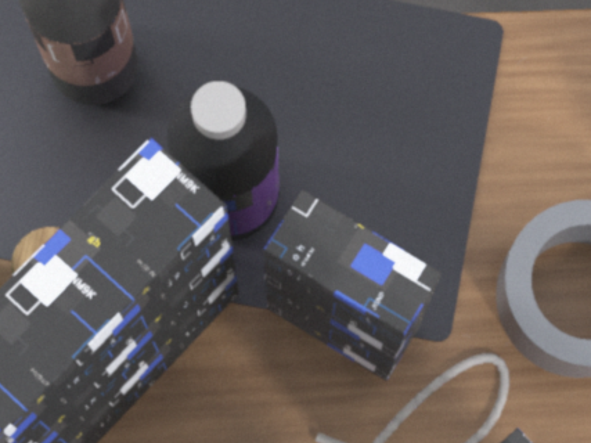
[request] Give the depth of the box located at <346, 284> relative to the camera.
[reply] 88 cm
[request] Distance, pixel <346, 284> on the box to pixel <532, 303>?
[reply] 17 cm
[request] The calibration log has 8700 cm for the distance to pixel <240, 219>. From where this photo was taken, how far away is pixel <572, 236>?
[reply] 104 cm
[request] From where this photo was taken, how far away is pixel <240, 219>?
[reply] 8700 cm can't be right. It looks like about 101 cm.
